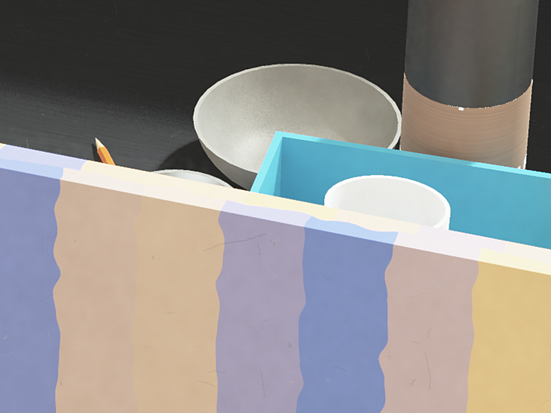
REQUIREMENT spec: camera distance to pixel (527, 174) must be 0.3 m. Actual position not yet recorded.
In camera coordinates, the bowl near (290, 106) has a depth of 2.8 m.
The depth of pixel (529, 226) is 2.5 m.
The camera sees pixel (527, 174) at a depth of 2.5 m.
